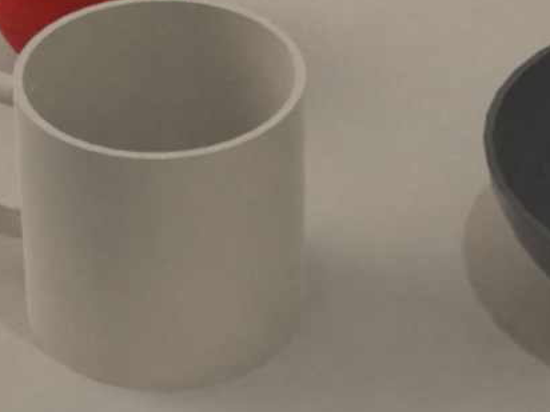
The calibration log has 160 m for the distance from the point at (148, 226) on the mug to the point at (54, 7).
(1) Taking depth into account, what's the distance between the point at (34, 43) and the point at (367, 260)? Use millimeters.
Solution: 140 millimetres.
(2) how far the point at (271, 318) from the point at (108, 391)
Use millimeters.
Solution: 57 millimetres.
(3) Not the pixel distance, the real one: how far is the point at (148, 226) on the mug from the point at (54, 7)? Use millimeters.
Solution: About 163 millimetres, going by the photo. Is 160 m a typo?
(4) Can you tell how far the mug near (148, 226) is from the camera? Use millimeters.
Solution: 911 millimetres.
